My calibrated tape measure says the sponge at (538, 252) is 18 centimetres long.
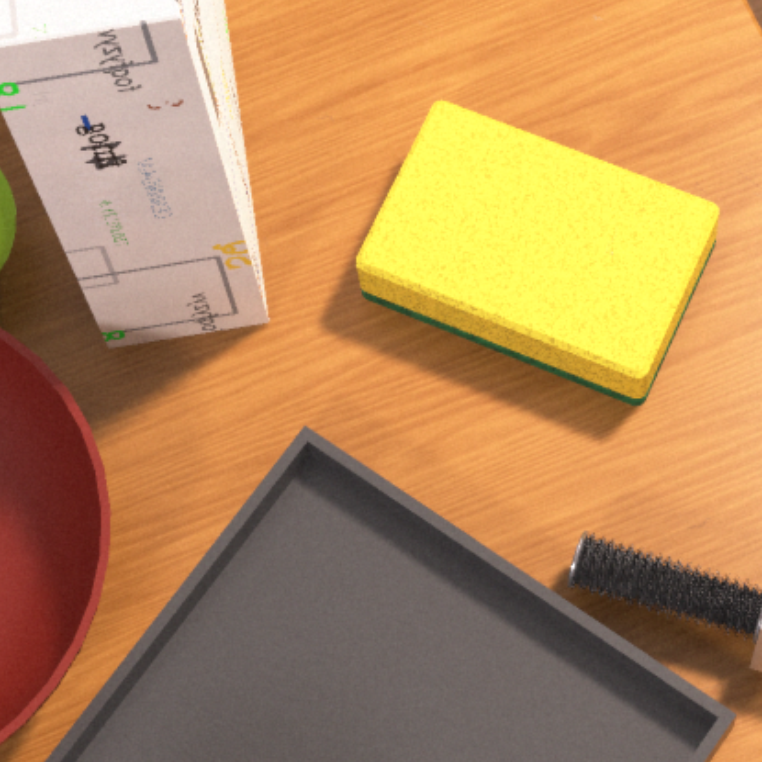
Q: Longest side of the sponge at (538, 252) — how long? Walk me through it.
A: Real size = 18.0 cm (your figure)
No estimate is needed, so the answer is 18.0 cm.
